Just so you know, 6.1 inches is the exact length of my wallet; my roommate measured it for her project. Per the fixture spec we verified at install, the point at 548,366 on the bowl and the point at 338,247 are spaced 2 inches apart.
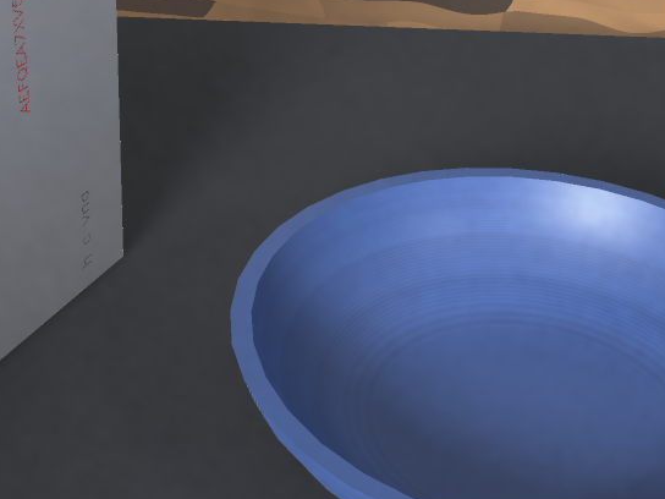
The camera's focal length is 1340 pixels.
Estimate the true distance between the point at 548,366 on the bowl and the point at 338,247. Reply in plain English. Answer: Taking depth into account, the point at 548,366 on the bowl and the point at 338,247 are 2 inches apart.
